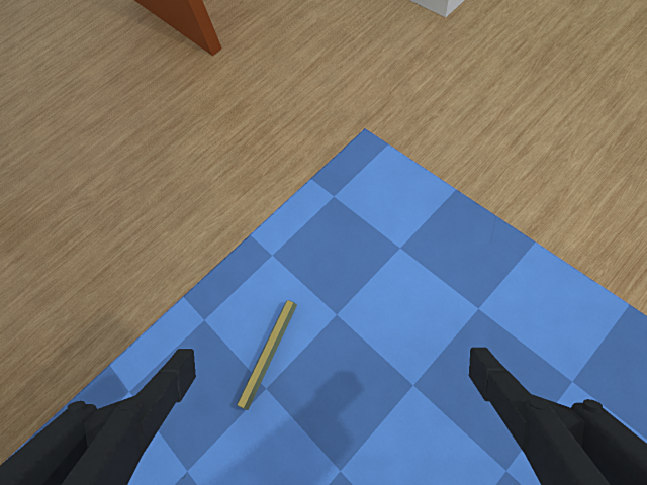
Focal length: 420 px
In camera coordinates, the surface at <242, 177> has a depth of 121.4 centimeters.
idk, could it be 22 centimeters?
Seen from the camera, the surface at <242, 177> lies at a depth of 121.4 centimeters.
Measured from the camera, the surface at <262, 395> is 21.7 centimeters away.
